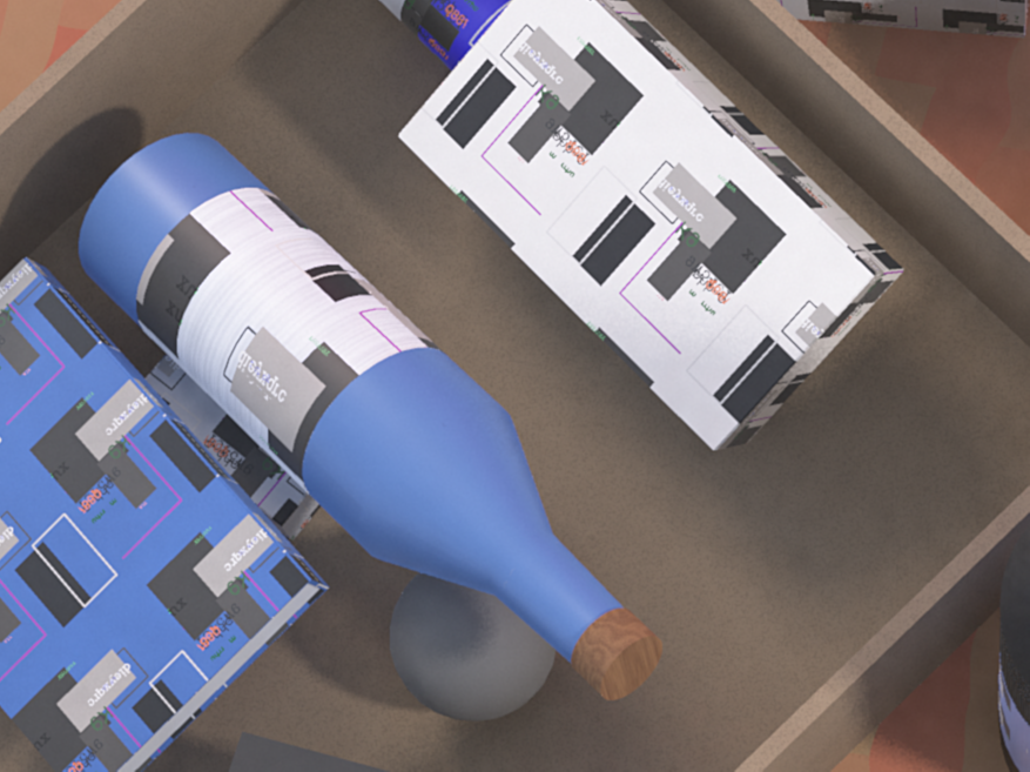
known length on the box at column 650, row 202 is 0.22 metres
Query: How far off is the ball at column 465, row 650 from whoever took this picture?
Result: 1.87 metres
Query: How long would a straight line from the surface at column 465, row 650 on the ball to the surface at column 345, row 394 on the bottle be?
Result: 0.14 metres
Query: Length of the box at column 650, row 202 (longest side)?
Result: 0.22 metres
